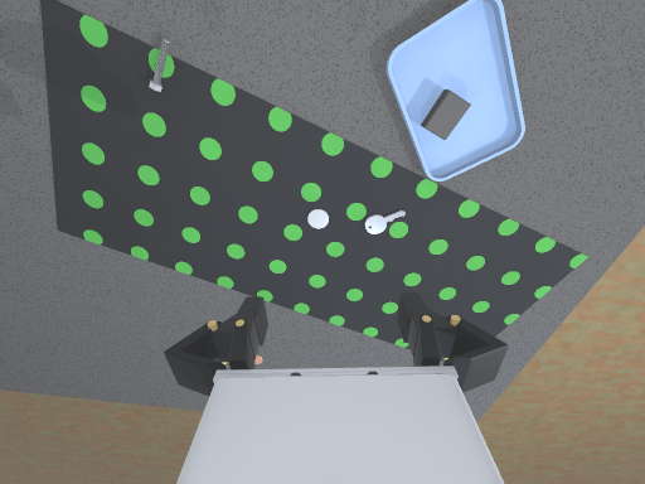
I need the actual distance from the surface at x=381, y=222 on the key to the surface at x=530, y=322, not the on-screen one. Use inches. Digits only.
11.1
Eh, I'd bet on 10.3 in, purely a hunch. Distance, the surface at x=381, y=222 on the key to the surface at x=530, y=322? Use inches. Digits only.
11.1
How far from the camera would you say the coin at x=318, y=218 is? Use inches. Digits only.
12.4
